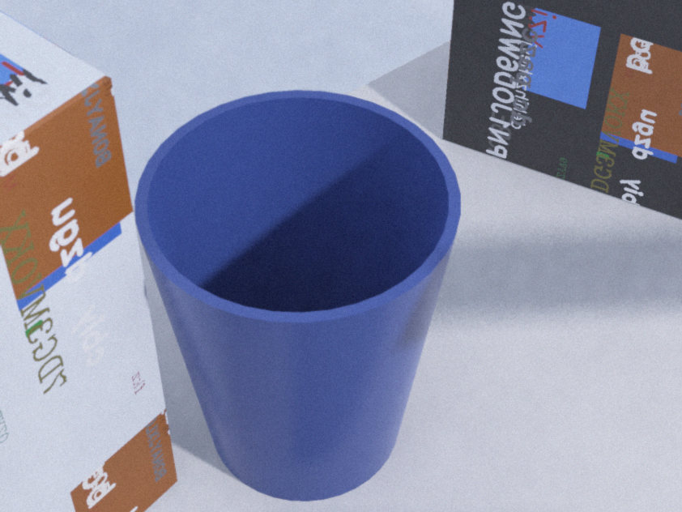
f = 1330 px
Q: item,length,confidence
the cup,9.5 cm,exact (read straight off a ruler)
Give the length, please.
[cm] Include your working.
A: Physical span ≈ 9.5 cm (given)
No estimate is needed, so the answer is 9.5 cm.
